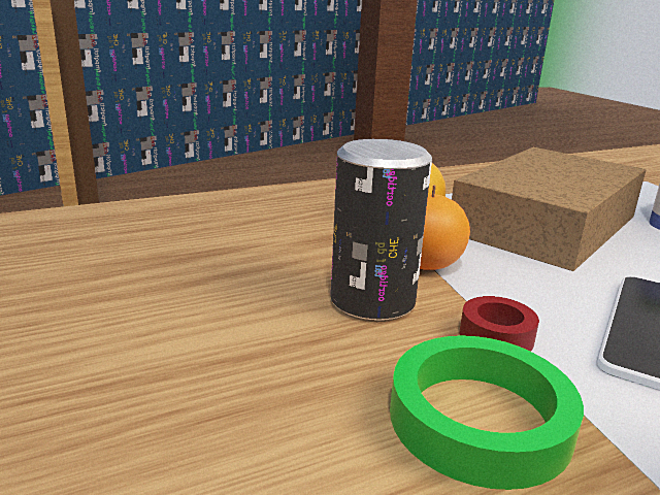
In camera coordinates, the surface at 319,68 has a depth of 348cm.
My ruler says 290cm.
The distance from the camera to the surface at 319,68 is 290cm.
